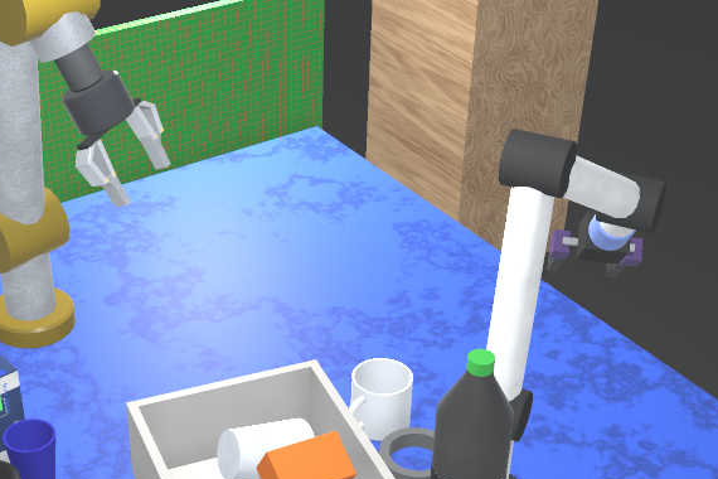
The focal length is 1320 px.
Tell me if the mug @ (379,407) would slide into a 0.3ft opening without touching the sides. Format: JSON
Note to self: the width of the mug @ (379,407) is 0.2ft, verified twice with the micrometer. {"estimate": true}
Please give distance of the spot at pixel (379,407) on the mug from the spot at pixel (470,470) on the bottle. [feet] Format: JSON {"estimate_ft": 0.8}
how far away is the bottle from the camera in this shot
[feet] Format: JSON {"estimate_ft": 3.6}
